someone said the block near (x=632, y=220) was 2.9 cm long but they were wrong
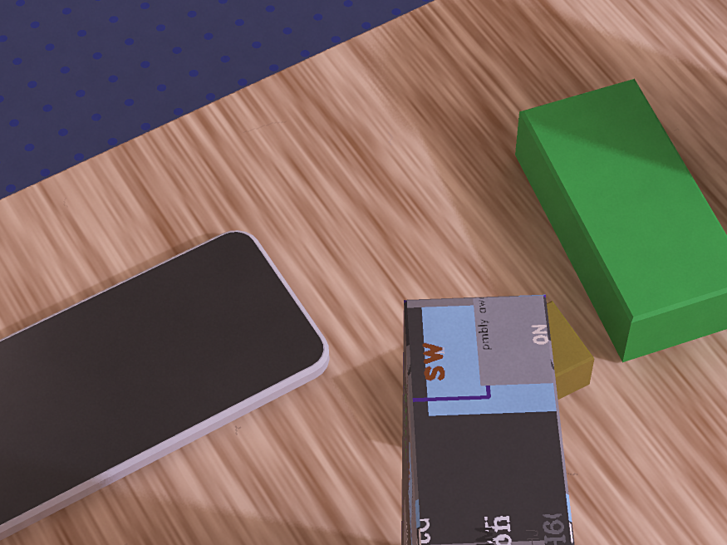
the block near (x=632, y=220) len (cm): 10.9
